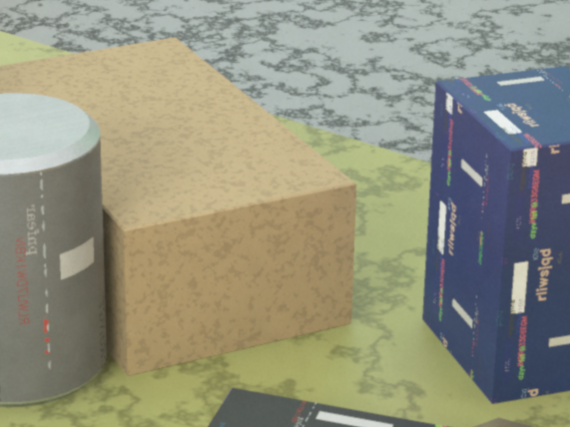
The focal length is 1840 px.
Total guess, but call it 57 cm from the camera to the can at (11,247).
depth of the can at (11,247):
71 cm
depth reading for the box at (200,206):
75 cm
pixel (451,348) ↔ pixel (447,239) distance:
5 cm
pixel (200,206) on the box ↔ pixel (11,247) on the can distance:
9 cm
